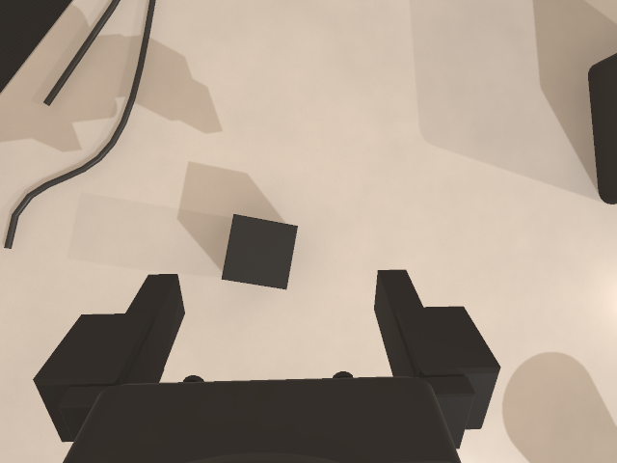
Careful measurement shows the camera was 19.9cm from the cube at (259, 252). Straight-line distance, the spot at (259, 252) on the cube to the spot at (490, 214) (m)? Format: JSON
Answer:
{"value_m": 0.16}
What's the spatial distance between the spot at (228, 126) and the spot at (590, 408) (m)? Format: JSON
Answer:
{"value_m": 0.307}
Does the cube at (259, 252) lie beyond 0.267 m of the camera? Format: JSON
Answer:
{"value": false}
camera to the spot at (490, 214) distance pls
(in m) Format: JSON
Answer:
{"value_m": 0.259}
